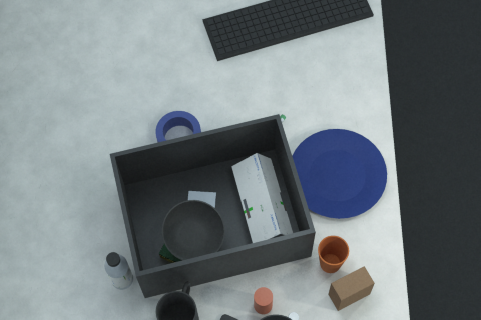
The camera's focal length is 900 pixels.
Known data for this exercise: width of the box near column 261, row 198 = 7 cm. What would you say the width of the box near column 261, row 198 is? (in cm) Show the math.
Real size ≈ 7.0 cm (from the question)
There's nothing to calculate: the width is 7.0 cm.
